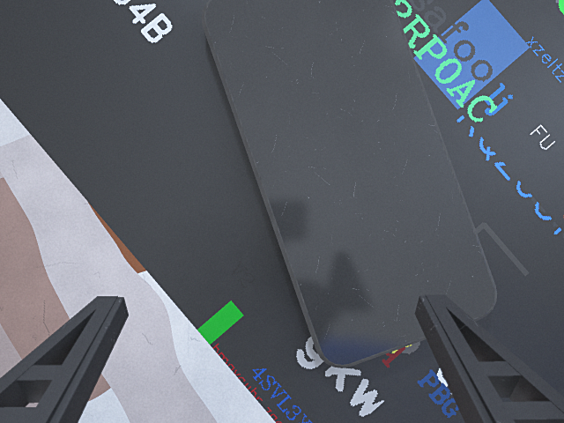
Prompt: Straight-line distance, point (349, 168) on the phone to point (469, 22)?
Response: 8.3 centimeters

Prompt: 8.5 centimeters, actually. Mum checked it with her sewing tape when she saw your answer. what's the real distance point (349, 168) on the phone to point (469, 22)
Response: 8.5 centimeters

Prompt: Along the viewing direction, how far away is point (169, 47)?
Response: 15.4 centimeters

